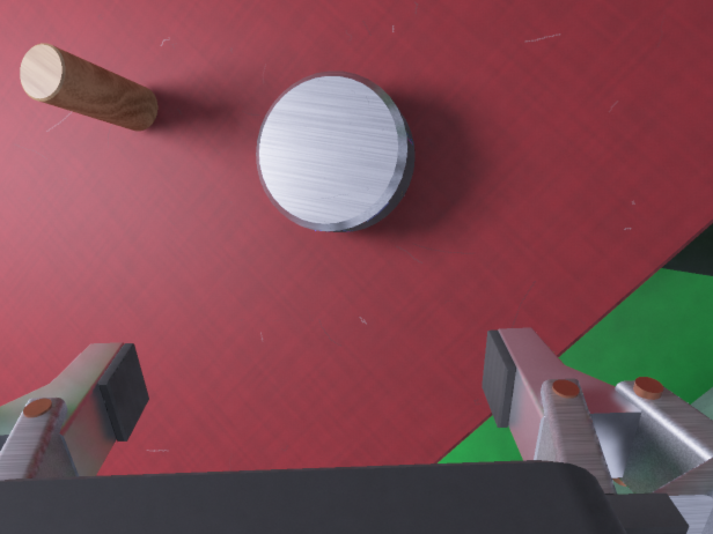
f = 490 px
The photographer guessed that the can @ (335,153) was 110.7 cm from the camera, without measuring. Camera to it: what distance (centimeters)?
25.6 cm
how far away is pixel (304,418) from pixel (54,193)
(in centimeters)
23.9 cm
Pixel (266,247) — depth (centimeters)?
30.7 cm
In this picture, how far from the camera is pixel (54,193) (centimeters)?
34.8 cm
